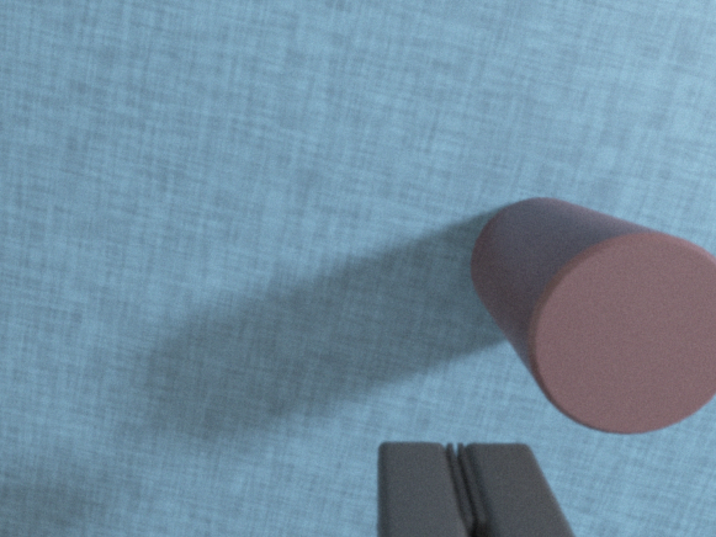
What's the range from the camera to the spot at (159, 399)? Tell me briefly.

That's 7.9 in.

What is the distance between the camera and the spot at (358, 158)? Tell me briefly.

7.1 in.

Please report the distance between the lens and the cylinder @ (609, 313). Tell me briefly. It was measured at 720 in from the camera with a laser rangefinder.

About 4.5 in, going by the photo. Is 720 in a typo?

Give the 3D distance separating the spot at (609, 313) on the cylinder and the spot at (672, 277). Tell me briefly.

Just about 0.5 in.

